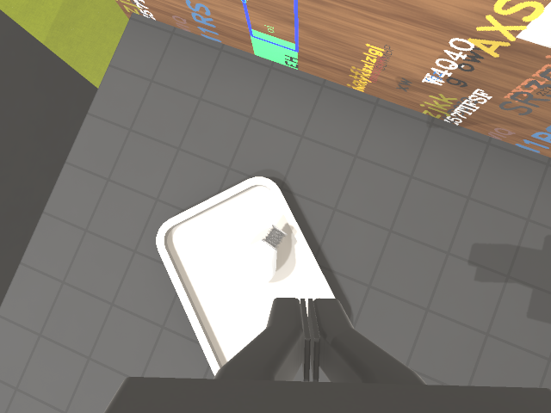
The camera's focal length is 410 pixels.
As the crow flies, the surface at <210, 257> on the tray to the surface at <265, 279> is 0.053 m.
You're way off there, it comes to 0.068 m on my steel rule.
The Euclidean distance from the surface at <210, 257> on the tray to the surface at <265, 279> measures 0.068 m.
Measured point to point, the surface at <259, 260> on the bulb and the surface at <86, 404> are 0.23 m apart.
